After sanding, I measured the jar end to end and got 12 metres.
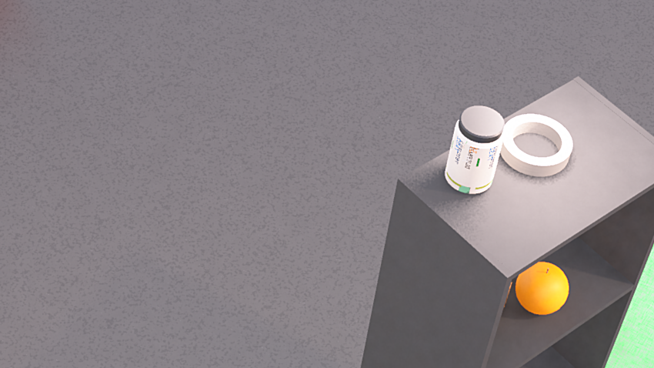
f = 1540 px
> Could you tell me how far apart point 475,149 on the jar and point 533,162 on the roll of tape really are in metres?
0.14 metres.
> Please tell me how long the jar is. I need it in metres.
12 metres can't be right. It looks like about 0.13 metres.
